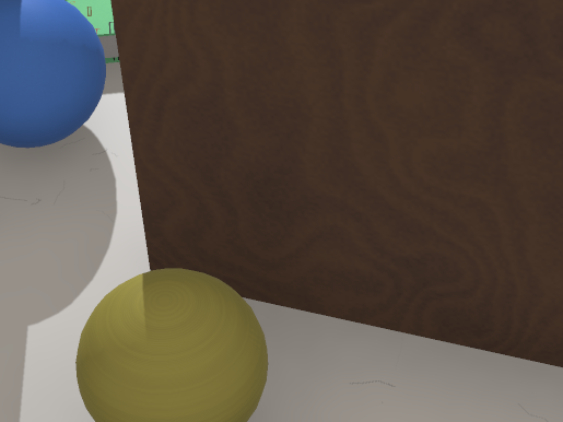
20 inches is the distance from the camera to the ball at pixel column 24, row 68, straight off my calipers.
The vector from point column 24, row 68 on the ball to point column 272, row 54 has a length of 5 inches.
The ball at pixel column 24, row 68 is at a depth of 20 inches.
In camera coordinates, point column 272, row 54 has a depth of 16 inches.
